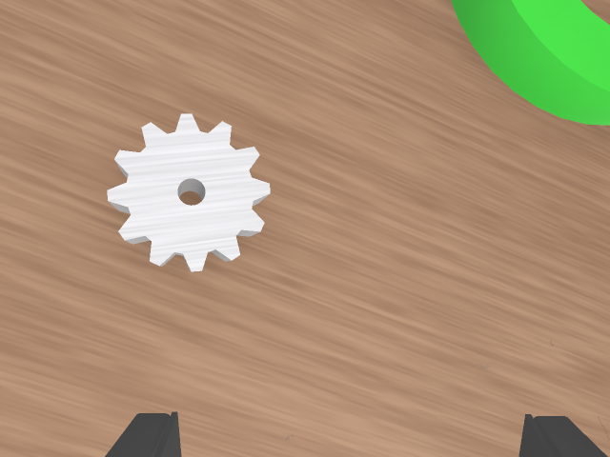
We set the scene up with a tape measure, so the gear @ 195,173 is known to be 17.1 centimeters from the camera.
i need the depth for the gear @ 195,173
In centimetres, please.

17.1 cm

